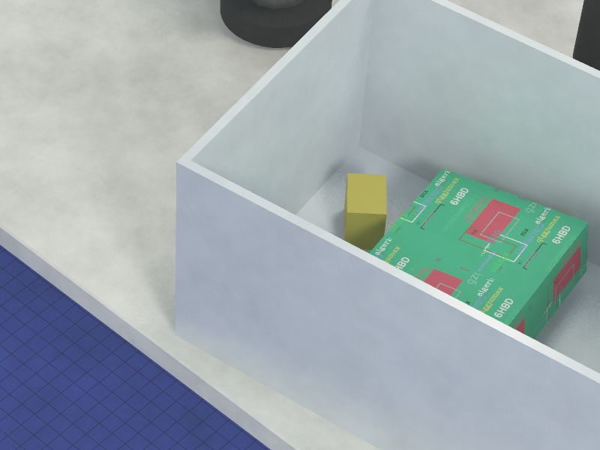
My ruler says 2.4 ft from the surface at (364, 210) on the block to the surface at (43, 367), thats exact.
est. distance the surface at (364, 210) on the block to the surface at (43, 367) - 2.4 ft
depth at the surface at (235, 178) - 4.8 ft
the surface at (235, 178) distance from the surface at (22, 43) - 1.1 ft
